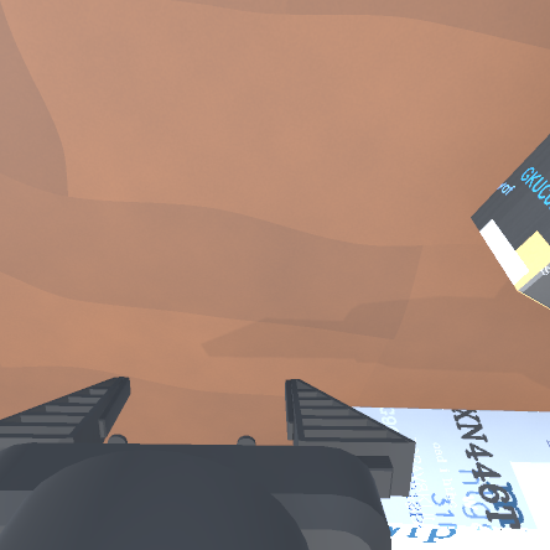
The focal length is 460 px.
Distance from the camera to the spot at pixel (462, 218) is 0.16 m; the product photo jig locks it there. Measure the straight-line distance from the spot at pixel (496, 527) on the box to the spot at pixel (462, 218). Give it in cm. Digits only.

11.8

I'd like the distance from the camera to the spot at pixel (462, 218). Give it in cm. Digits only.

16

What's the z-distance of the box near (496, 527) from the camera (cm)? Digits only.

17.2

